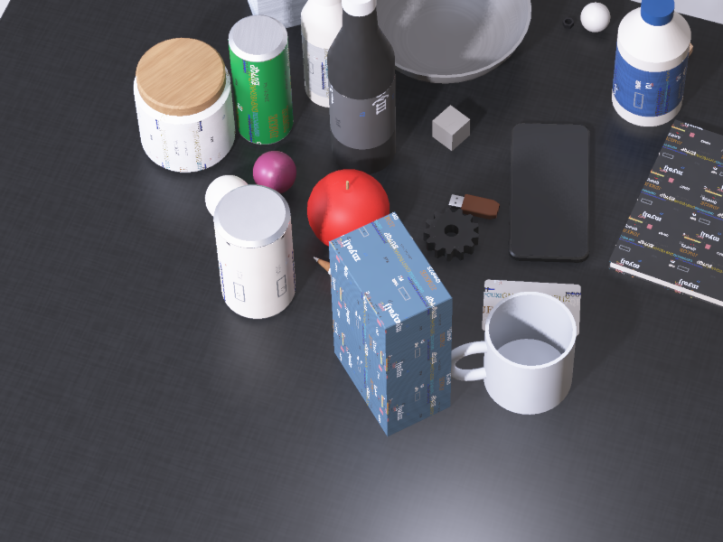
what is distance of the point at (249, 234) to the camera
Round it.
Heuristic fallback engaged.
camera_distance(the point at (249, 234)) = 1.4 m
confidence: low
2.3 m
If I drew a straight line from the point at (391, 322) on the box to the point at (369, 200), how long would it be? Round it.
0.2 m
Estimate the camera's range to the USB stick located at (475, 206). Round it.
2.4 m
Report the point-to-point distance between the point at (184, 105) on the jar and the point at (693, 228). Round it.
0.5 m
